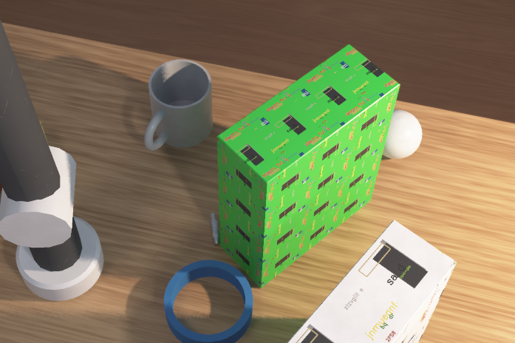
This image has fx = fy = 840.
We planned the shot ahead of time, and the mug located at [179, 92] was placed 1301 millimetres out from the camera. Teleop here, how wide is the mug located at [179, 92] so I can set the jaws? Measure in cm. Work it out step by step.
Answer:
Distance from the camera ≈ 130.1 cm (your figure)
Edges: (151, 104), (211, 104)
Size in the image = 211 − 151 = 60 px
Real size = distance from the camera × size in the image ÷ focal length = 130.1 × 60 ÷ 840 = 9.3 cm
